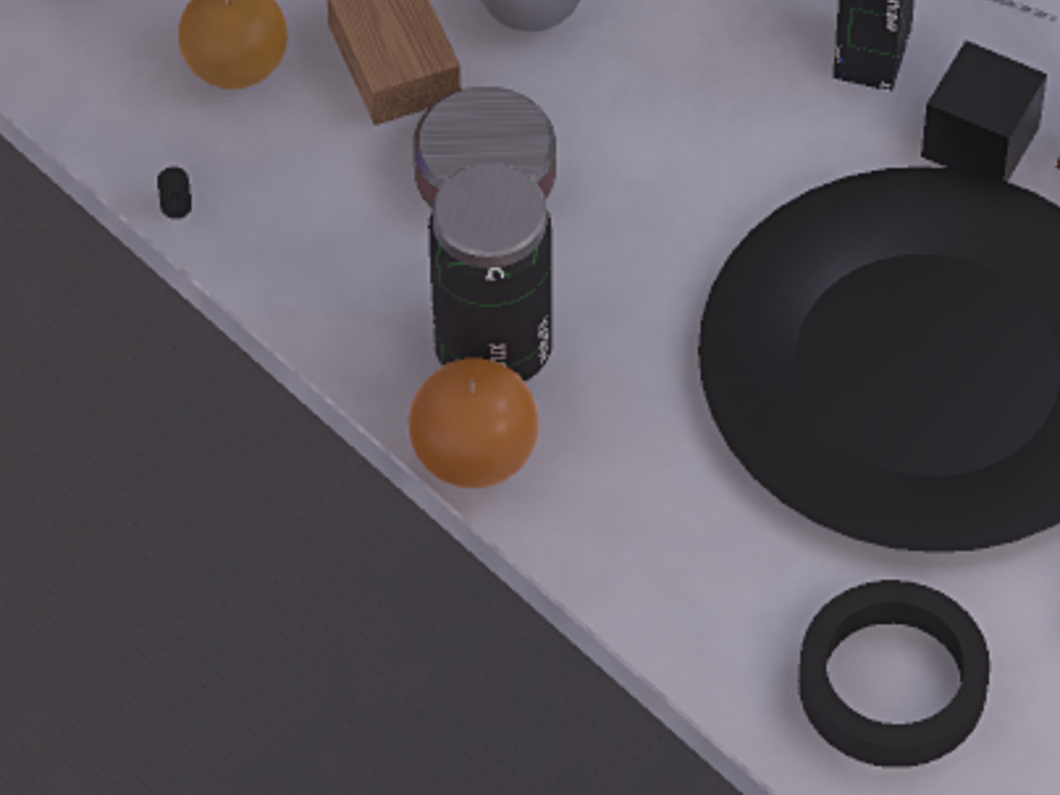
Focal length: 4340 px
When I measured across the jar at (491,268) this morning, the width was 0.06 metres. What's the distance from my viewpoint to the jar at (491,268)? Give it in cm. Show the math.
True size = 6.0 cm (given)
Endpoints: (432, 274), (550, 269)
Size in pixels = √((550 - 432)² + (274 - 269)²) = 118 px
Depth = focal length × true size / size in pixels = 4340 × 6.0 / 118 = 220.7 cm
